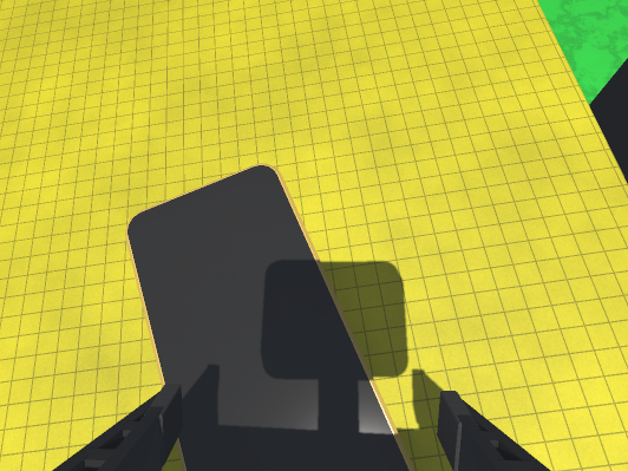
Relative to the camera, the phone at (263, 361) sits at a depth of 0.157 m.
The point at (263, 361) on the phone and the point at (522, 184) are 0.138 m apart.
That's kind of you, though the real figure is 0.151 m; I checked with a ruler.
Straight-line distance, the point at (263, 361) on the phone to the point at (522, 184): 0.151 m.
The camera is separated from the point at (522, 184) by 0.203 m.
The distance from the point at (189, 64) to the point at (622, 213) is 0.25 m.
